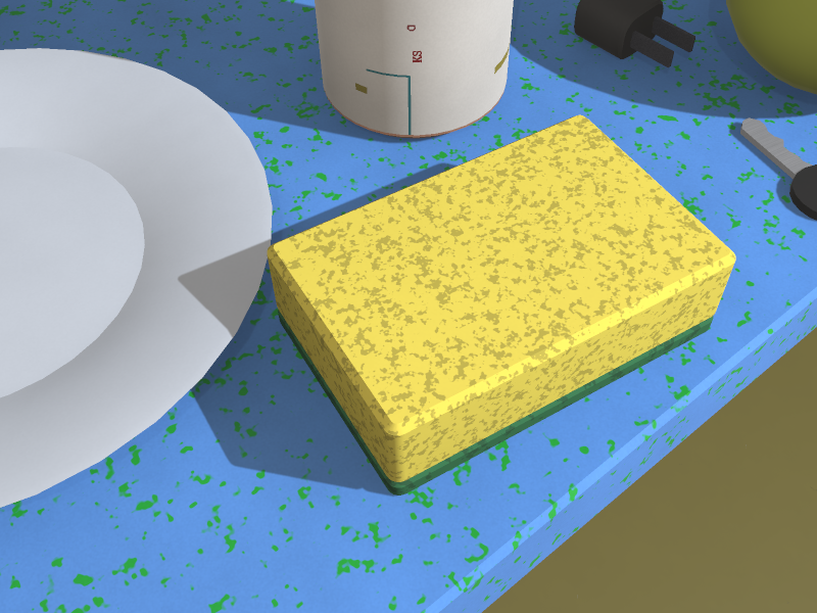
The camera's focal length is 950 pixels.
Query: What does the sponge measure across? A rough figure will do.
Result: 7 cm, roughly.
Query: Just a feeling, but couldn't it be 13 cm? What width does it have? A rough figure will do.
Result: Around 7 cm, I'd say.
